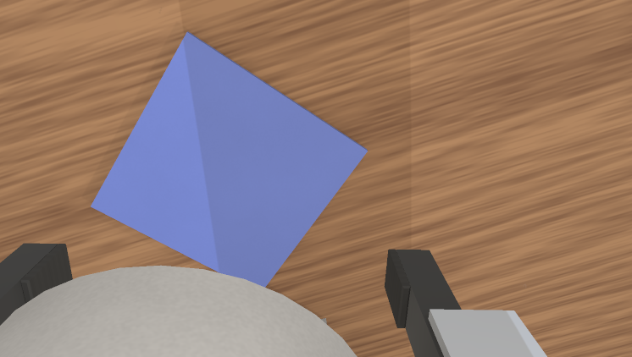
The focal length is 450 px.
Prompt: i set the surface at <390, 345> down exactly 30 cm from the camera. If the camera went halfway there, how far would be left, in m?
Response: 0.15

